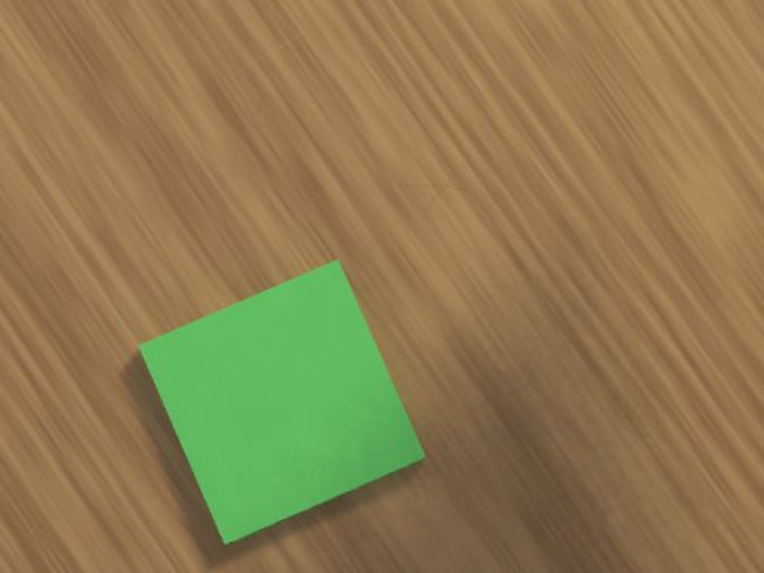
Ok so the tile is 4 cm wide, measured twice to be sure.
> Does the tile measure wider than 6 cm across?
Nope
